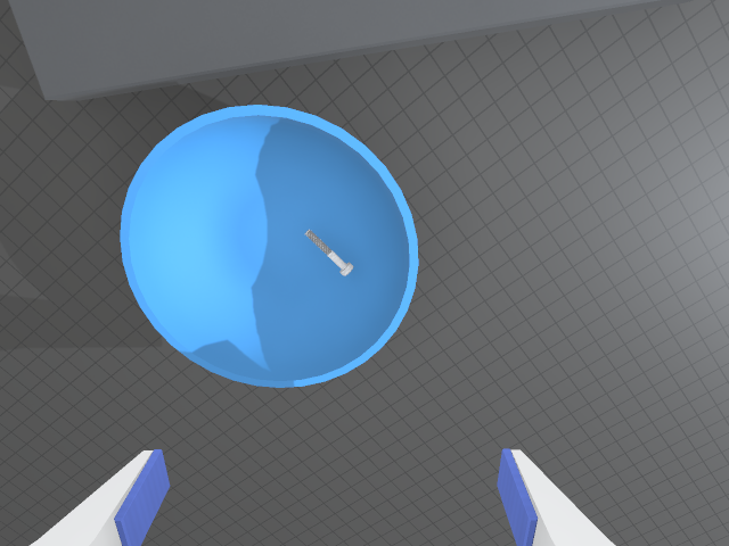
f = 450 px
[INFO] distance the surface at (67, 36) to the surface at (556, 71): 16.4 cm.
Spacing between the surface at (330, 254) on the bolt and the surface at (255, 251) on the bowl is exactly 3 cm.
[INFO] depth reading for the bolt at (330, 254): 16.6 cm.
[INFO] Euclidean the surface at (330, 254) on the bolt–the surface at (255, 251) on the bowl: 3 cm.
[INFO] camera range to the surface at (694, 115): 15.5 cm.
